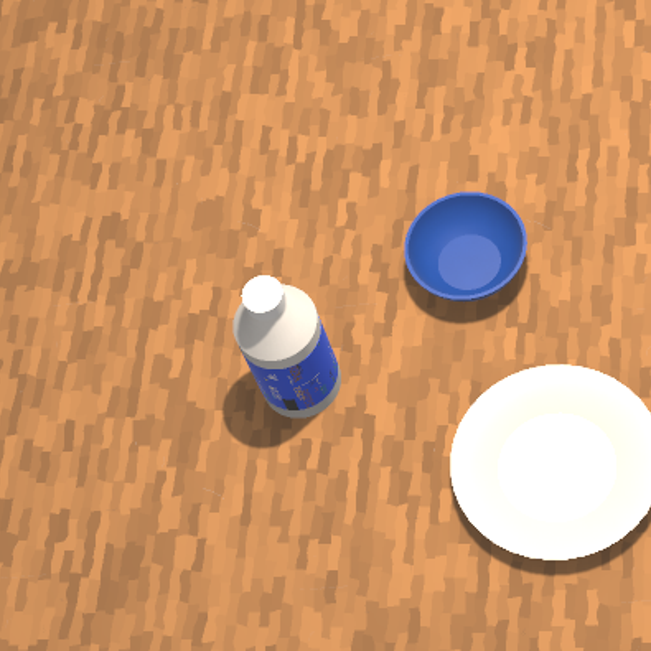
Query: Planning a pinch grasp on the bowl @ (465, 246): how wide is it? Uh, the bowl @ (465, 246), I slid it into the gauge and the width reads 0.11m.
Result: 0.11m wide.
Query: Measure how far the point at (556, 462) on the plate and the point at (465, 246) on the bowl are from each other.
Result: 0.24m
